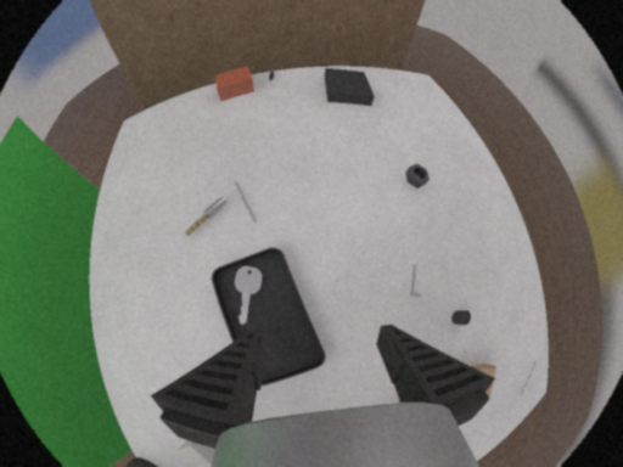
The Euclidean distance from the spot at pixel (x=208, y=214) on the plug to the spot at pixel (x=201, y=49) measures 40 cm.
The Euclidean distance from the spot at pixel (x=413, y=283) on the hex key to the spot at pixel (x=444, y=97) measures 40 cm.
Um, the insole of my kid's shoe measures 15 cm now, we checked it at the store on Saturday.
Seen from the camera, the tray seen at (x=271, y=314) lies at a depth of 18 cm.
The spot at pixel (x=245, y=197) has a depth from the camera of 21 cm.
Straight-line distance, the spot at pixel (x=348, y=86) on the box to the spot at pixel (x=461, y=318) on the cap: 34 cm.
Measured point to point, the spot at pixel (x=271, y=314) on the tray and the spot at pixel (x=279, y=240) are 7 cm apart.
